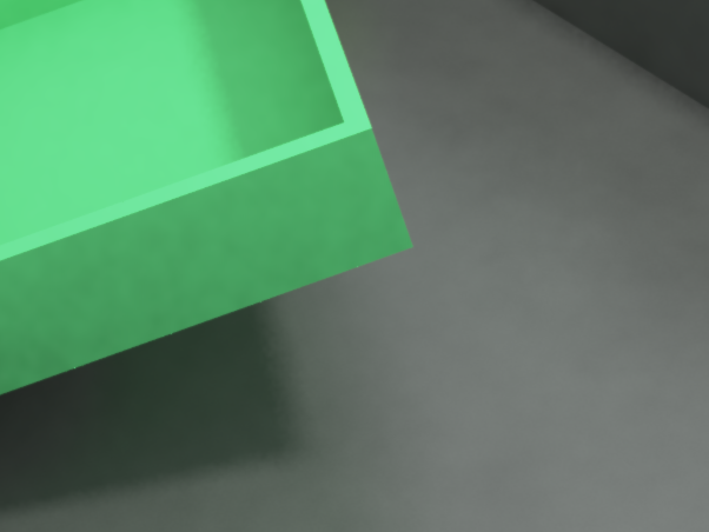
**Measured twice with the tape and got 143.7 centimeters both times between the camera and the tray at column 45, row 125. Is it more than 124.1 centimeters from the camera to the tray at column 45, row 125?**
yes

